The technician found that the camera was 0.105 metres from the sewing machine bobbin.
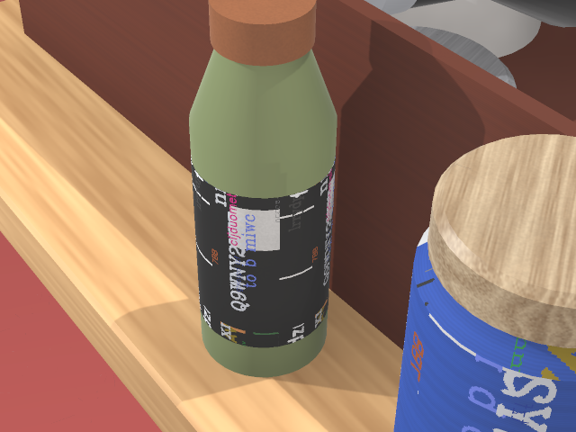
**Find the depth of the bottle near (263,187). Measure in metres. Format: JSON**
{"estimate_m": 0.313}

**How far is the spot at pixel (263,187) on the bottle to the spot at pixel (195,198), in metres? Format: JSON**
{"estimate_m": 0.03}

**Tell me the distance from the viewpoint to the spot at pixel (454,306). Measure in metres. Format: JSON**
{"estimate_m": 0.225}

